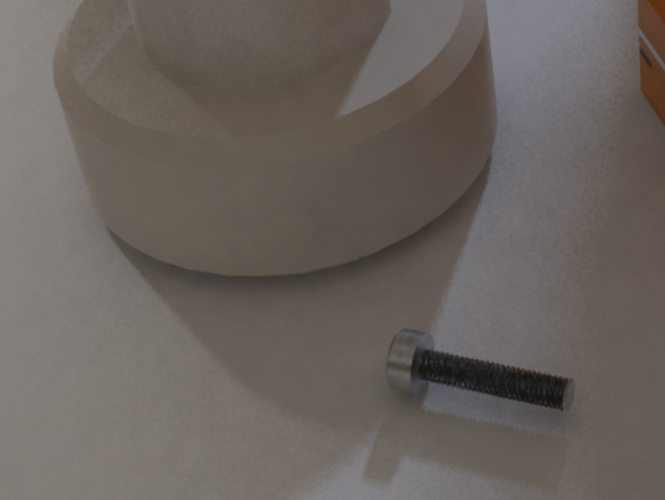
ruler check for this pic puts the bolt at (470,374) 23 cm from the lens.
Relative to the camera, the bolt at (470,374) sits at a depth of 23 cm.
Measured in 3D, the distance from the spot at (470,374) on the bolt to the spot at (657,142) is 6 cm.
